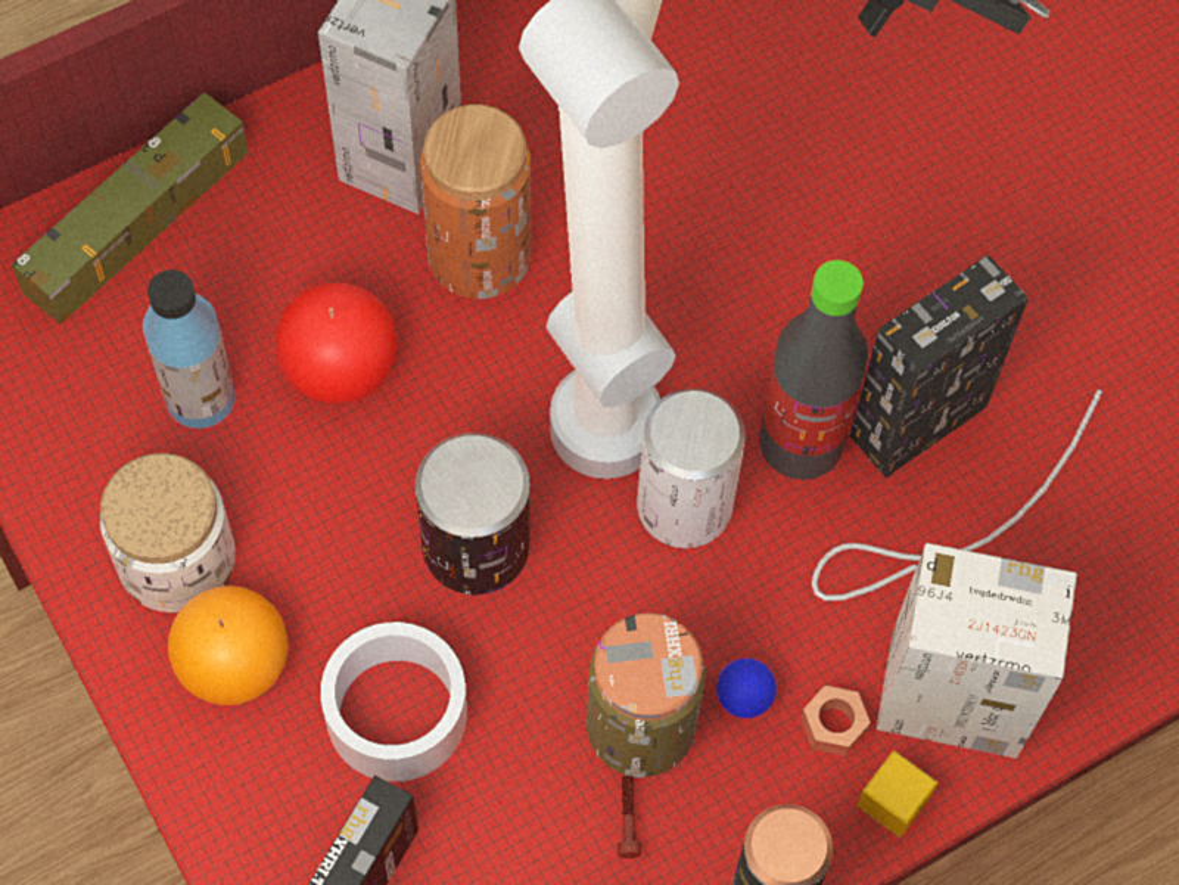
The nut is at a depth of 1.62 metres.
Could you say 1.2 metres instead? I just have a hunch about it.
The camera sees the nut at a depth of 1.62 metres.
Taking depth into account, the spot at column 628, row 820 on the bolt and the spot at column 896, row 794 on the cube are 0.17 metres apart.
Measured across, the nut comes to 0.04 metres.
